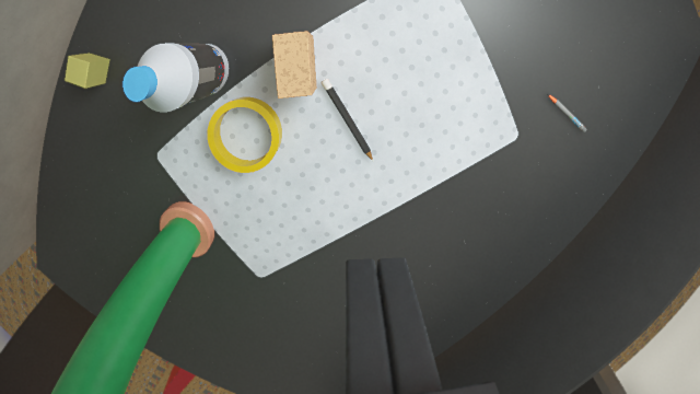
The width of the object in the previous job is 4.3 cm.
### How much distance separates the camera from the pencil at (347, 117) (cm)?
37.1

